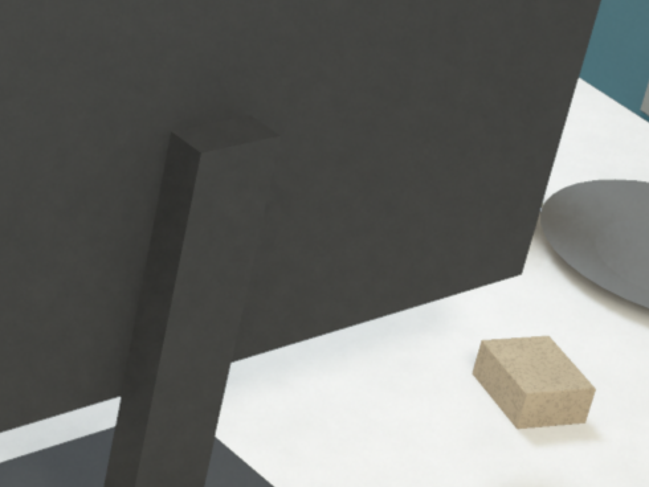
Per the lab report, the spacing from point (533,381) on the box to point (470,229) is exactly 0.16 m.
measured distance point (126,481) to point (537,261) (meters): 0.564
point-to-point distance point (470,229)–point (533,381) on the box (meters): 0.16
